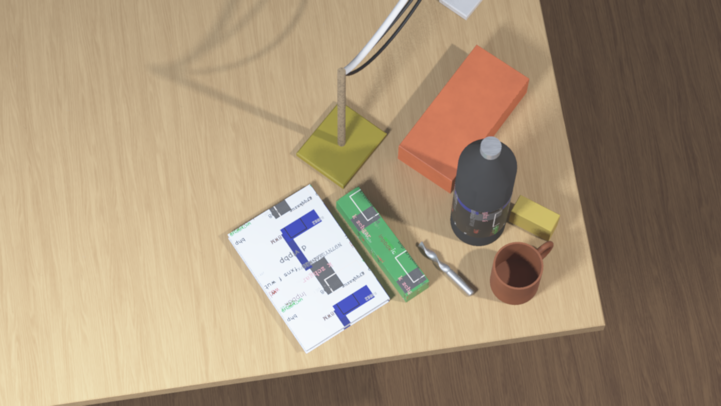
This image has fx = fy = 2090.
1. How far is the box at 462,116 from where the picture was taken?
3.29 m.
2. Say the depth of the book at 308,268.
3.24 m.
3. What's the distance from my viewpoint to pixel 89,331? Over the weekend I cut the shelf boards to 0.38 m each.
3.22 m.
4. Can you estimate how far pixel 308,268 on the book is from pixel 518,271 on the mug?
0.33 m.
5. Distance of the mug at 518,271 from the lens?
3.26 m.
